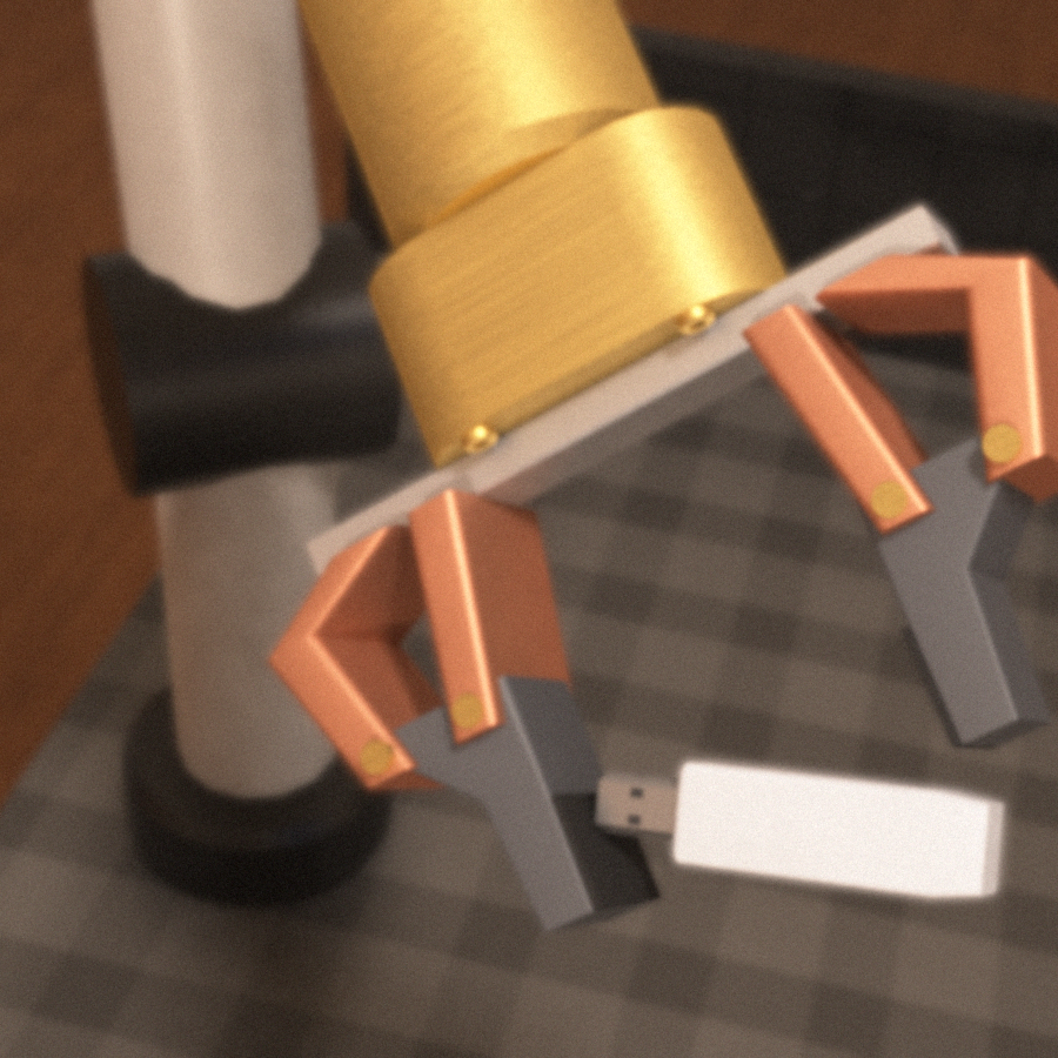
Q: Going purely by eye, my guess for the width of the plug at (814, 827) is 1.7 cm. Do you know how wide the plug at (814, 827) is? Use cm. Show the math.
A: Depth ≈ 24.3 cm
Edges: (793, 878), (805, 772)
Size in pixels = √((805 - 793)² + (878 - 772)²) = 107 px
Focal length ≈ 1950 px
Actual size = depth × size in pixels / focal length = 24.3 × 107 / 1950 = 1.3 cm
